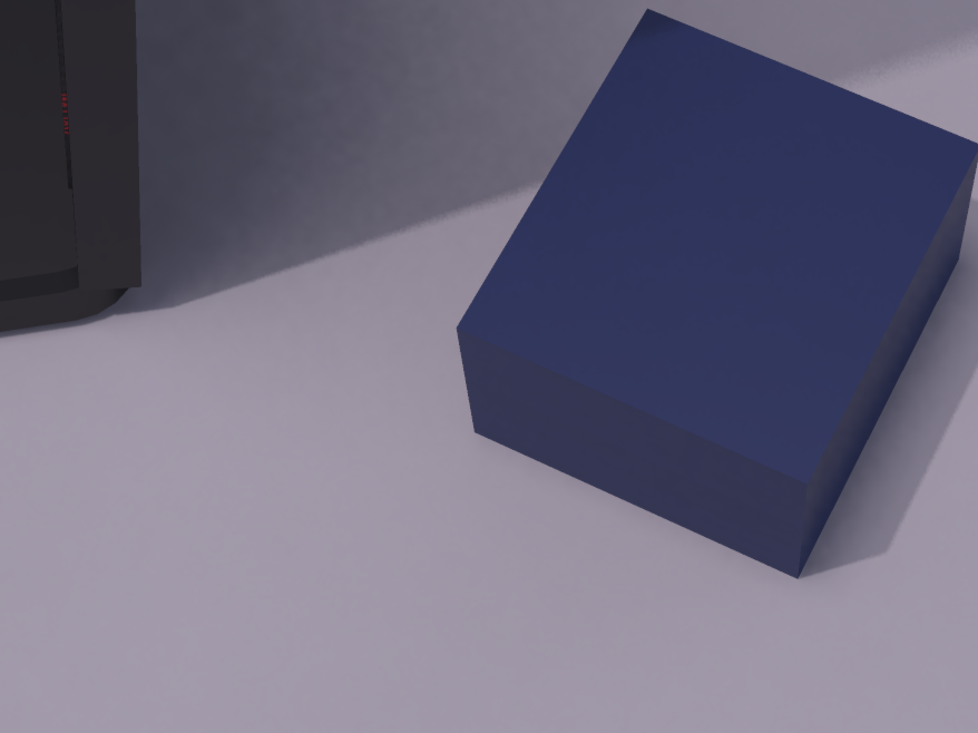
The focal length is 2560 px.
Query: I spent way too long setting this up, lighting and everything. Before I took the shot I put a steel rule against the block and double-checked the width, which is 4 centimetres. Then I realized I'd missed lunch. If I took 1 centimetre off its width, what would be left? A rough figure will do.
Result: 3 centimetres
